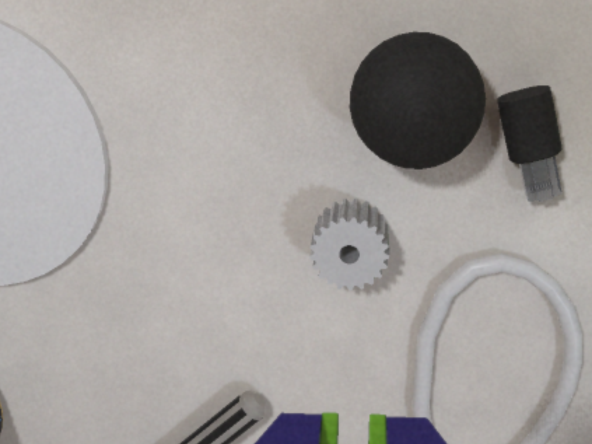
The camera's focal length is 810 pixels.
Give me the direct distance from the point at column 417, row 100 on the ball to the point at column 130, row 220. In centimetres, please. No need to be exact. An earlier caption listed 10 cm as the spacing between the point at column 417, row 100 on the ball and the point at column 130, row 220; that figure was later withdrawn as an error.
12
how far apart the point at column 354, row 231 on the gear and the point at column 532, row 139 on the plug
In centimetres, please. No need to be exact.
7
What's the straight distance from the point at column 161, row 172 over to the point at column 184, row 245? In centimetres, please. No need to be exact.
3
